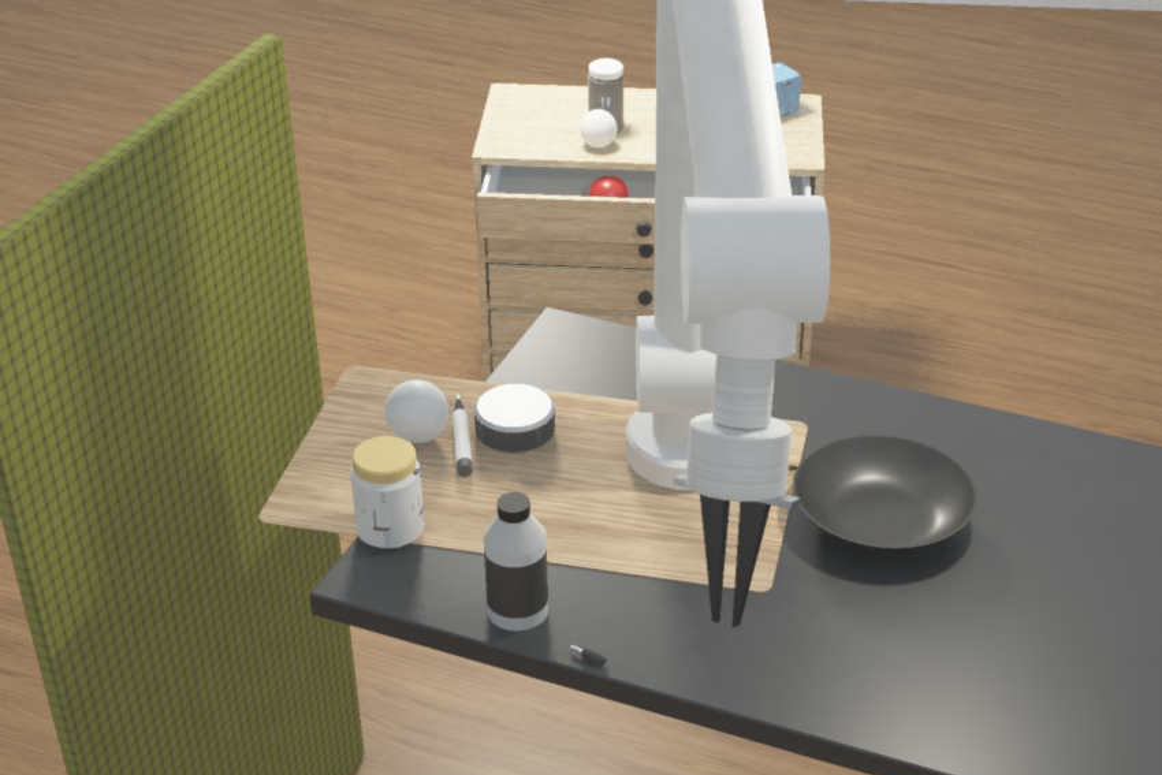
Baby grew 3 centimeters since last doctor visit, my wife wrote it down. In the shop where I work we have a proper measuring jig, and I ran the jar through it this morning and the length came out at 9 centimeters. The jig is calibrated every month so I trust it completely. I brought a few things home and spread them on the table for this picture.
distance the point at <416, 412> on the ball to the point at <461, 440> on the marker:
5 centimeters
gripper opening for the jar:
5 centimeters
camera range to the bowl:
156 centimeters
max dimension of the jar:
9 centimeters
